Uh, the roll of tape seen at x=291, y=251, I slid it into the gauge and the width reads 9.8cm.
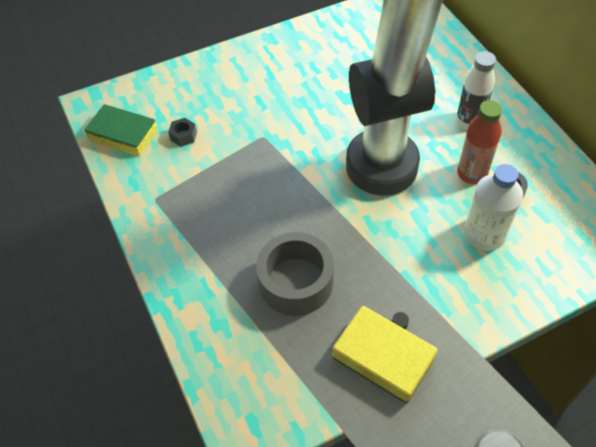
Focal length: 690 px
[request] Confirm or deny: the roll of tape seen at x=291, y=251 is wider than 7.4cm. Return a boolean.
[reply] True
